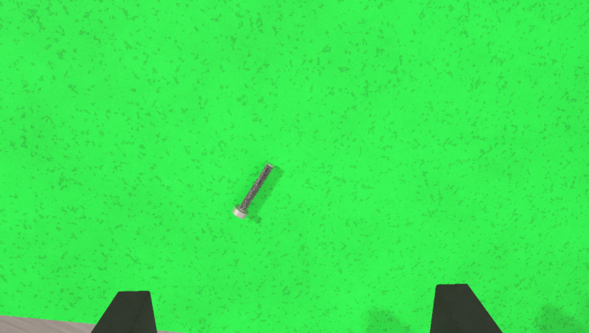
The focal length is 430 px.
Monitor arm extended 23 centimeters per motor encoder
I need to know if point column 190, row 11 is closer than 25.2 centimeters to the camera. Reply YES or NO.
YES.
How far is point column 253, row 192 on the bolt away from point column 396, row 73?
That's roughly 8.4 centimeters.
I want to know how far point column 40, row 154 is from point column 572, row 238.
My estimate is 27.4 centimeters.
